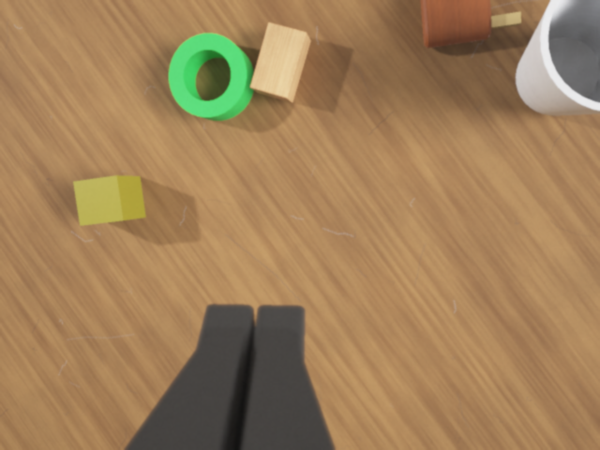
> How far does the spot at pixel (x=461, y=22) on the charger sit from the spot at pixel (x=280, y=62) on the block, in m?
~0.108 metres
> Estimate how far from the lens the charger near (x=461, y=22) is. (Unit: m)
~0.27 metres
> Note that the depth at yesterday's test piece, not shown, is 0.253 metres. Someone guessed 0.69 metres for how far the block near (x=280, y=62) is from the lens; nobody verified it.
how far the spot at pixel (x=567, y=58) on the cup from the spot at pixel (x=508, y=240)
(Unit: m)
~0.111 metres
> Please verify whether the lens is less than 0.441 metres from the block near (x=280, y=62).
yes
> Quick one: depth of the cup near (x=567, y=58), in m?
~0.273 metres
